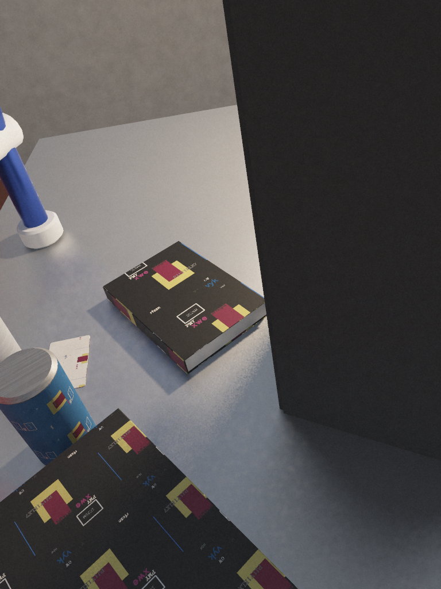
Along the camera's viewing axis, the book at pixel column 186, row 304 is 64.2 centimetres out.
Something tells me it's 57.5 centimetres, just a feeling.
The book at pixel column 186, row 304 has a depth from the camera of 64.2 centimetres.
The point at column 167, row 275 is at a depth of 69.1 centimetres.
